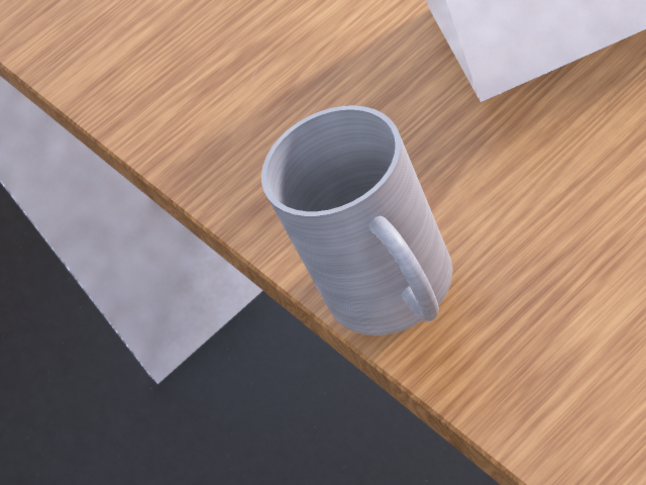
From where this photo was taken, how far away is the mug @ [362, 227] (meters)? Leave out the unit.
0.664

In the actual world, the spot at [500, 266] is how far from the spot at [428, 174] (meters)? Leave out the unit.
0.093

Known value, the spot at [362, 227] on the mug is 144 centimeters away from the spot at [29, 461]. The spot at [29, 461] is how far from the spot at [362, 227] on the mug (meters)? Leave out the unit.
1.44

